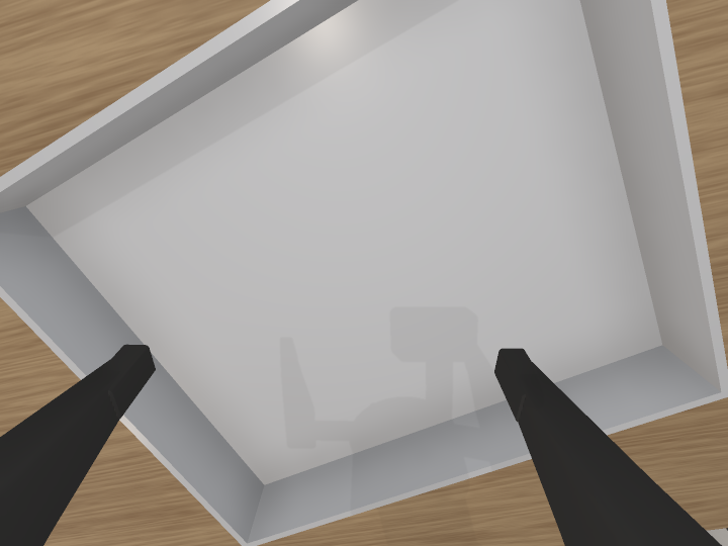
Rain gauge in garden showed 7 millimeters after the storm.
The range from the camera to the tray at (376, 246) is 224 millimeters.
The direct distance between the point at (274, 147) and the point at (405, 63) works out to 80 millimeters.
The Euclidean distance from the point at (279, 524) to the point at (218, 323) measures 151 millimeters.
